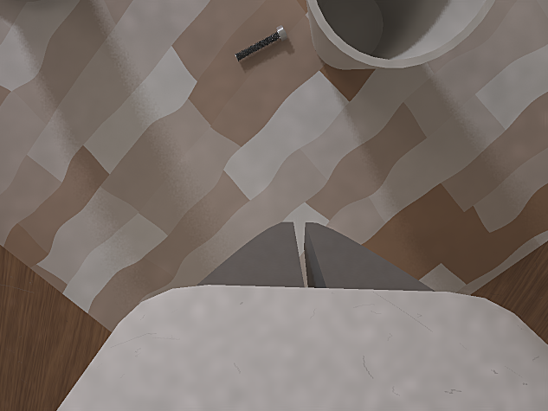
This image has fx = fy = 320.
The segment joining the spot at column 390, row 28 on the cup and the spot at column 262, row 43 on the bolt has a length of 8 cm.
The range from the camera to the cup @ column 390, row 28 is 20 cm.
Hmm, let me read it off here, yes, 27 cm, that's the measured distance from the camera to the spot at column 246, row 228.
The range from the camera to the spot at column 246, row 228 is 27 cm.
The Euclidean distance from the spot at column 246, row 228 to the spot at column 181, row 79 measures 13 cm.
